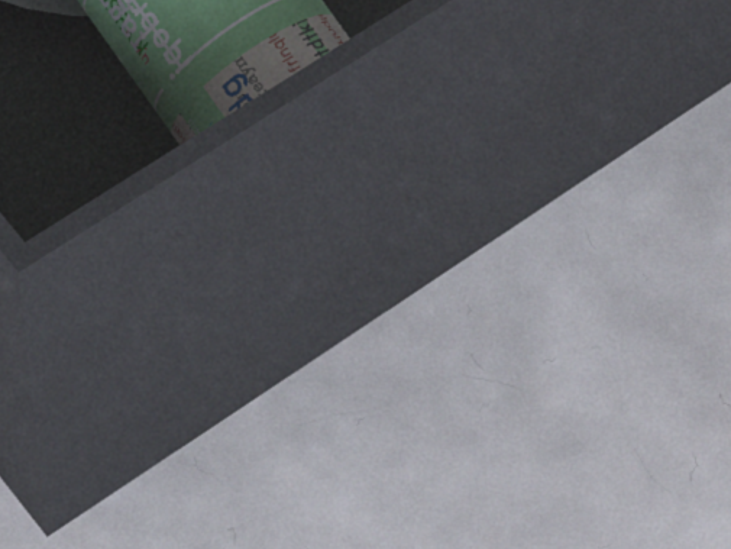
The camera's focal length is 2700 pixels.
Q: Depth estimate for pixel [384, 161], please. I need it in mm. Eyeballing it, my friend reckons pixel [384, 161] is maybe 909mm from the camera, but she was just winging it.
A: The z-distance from the camera to pixel [384, 161] is 817 mm.
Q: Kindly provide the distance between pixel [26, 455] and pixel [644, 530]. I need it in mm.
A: In the real scene, pixel [26, 455] and pixel [644, 530] are separated by 202 mm, point to point.
